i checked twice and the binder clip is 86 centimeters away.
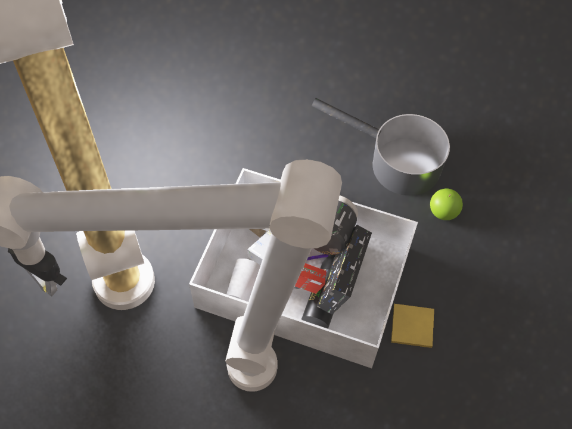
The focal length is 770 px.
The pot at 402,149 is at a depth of 187 centimeters.
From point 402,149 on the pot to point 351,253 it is 42 centimeters.
